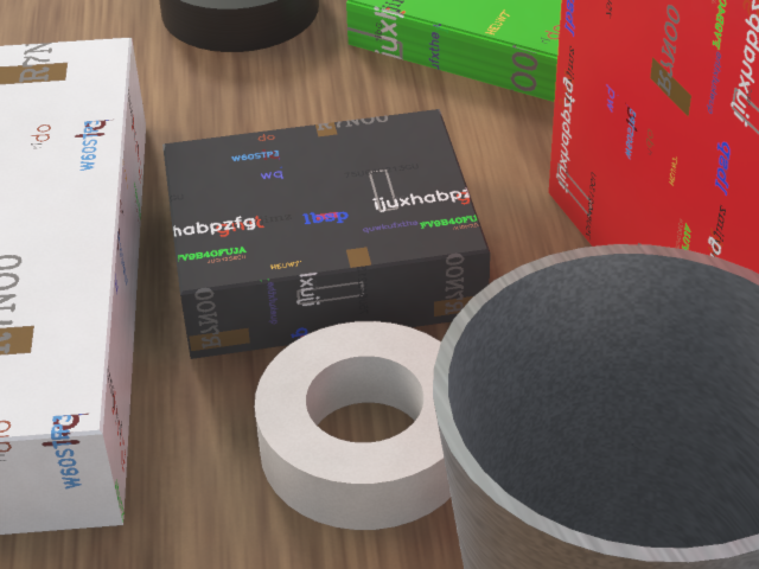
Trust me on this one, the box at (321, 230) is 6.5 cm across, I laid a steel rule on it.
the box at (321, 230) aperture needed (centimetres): 6.5
